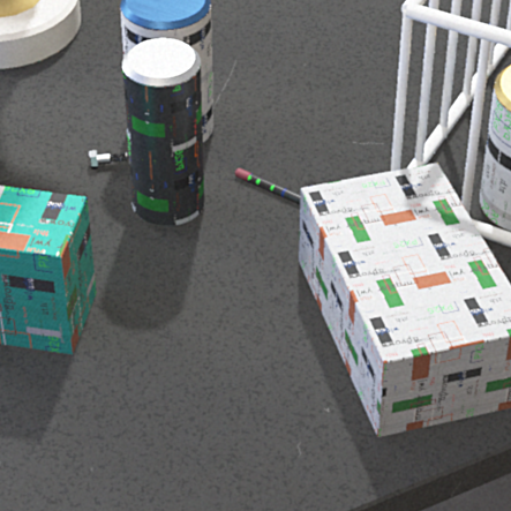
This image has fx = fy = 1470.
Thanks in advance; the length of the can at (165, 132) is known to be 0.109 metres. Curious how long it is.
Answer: 0.109 metres.
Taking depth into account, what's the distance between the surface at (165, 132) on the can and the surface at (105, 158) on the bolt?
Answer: 0.094 metres.
